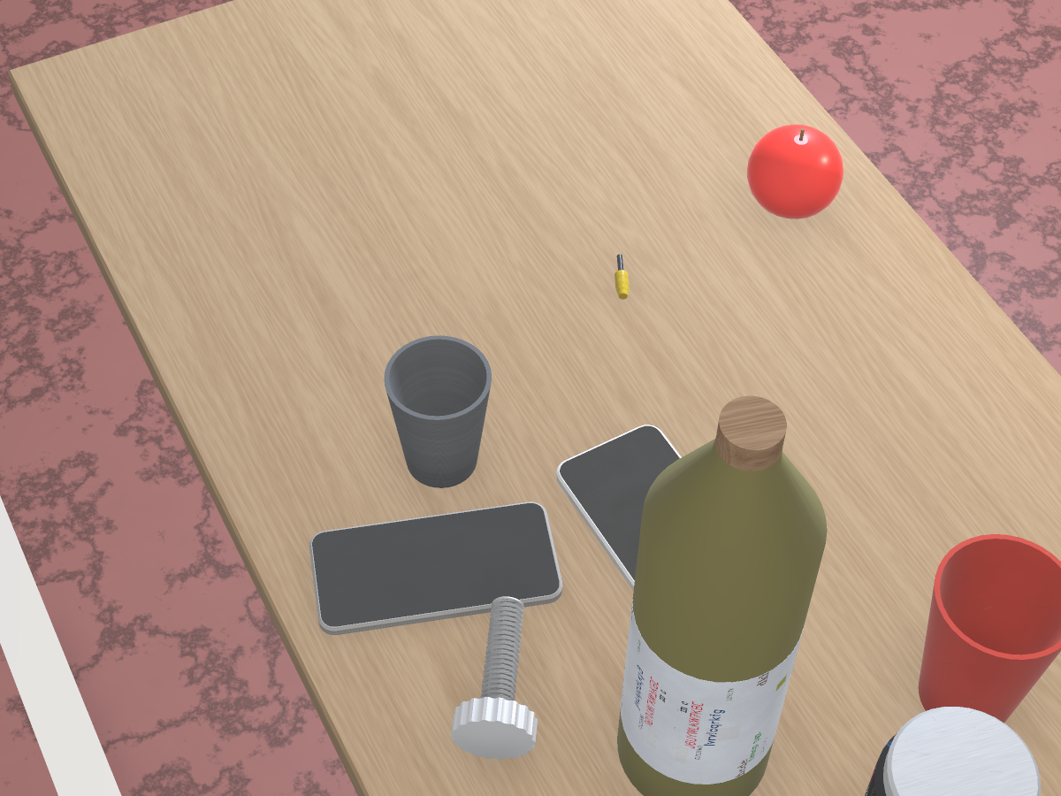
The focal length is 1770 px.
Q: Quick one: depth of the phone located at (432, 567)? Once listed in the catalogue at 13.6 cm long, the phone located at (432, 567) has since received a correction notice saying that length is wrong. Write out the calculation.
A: Actual span ~ 14.9 cm
Edge pixels: (314, 585), (554, 550)
Apparent span = sqrt((554 - 314)**2 + (585 - 550)**2) = 243 px
Depth = focal length * actual span / apparent span = 1770 * 14.9 / 243 = 108.5 cm
